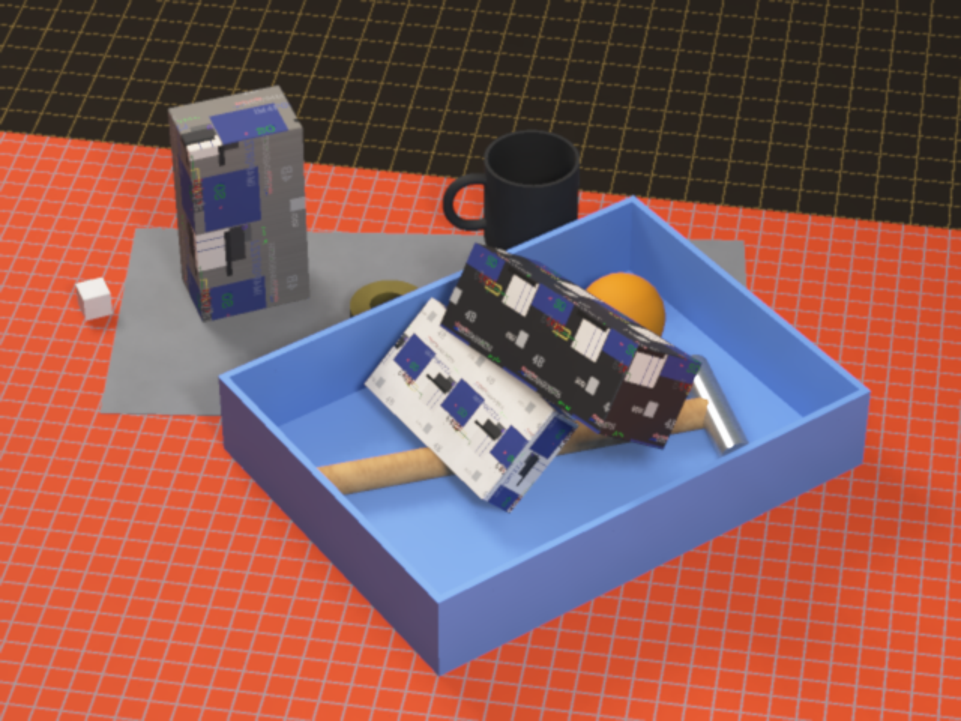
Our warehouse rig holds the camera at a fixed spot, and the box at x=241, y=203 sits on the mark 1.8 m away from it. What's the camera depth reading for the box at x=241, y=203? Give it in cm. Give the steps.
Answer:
Distance: about 180.0 cm (your figure)
Answer: 180.0 cm
